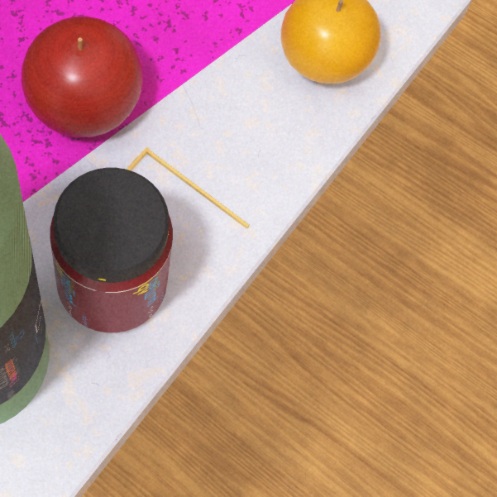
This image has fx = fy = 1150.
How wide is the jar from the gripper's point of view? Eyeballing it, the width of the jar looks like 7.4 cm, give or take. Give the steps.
Depth ≈ 60.0 cm
Opposite edges: (51, 250), (170, 250)
Span in pixels = 170 - 51 = 119 px
True span = depth * span in pixels / focal length = 60.0 * 119 / 1150 = 6.2 cm
